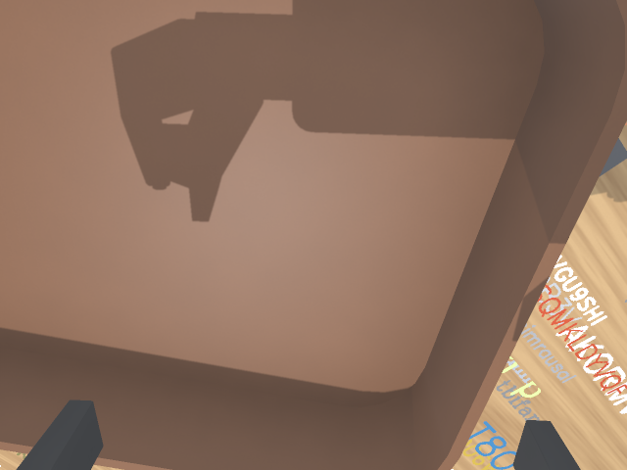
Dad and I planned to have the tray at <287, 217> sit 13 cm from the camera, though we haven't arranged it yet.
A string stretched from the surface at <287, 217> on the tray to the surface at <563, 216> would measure 9 cm.
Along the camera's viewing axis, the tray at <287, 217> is 18 cm out.
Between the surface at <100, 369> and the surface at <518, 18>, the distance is 22 cm.
